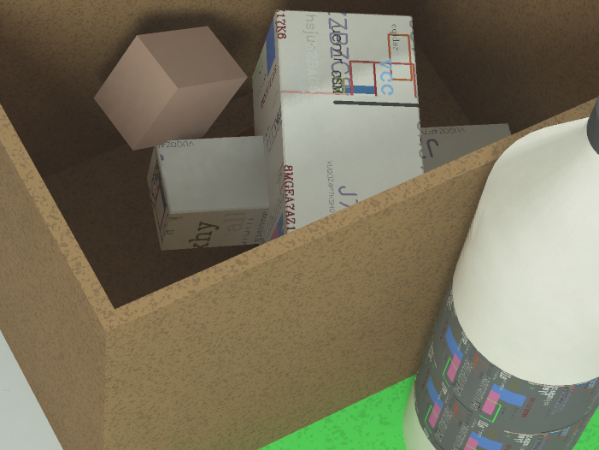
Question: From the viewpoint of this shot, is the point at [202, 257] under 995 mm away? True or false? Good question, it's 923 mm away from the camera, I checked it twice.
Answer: True.

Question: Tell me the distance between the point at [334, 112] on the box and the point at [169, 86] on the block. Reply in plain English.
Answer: Straight line: 72 mm.

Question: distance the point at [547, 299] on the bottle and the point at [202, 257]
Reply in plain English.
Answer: I get 264 mm.

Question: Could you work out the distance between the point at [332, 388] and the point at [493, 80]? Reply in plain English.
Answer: Straight line: 180 mm.

